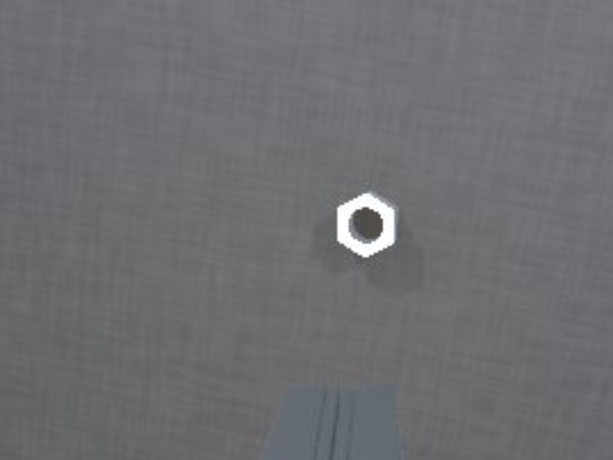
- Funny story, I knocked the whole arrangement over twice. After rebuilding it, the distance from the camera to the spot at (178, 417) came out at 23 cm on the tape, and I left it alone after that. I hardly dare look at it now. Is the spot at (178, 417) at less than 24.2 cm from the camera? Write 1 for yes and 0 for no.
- 1
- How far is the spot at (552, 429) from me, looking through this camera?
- The spot at (552, 429) sits 20 cm from the camera.
